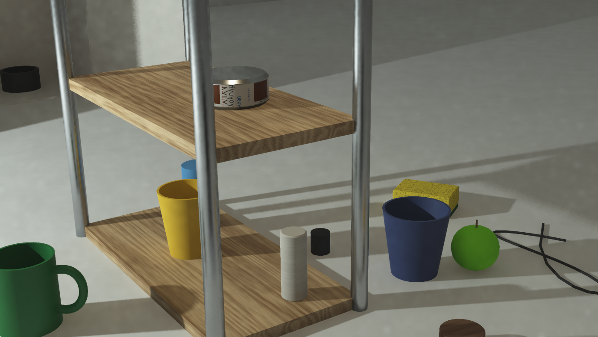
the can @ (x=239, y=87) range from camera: 91 centimetres
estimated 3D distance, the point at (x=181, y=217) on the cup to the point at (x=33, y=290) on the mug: 21 centimetres
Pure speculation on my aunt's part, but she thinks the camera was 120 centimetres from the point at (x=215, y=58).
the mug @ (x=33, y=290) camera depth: 88 centimetres
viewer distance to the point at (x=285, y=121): 87 centimetres
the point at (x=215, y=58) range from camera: 236 centimetres
